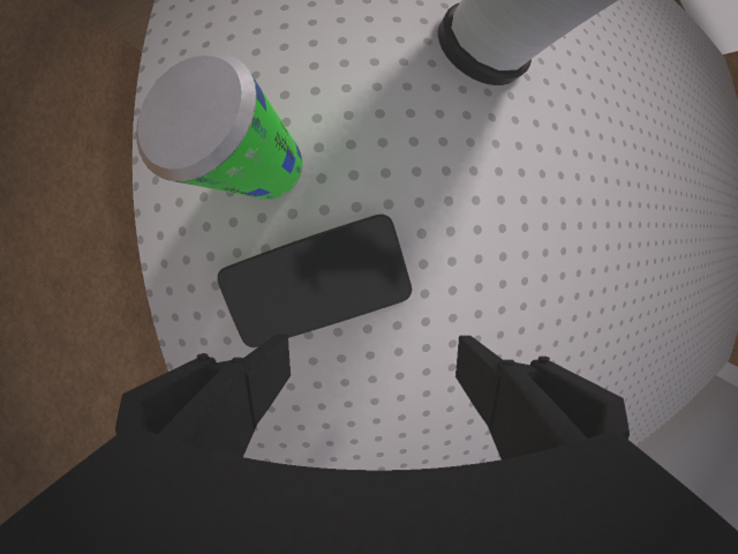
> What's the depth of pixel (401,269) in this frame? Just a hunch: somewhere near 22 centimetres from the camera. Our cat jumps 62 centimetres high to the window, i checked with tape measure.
Approximately 22.4 centimetres.
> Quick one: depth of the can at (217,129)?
I'd estimate 8 centimetres.
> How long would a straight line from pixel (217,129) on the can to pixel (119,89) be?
~78.4 centimetres
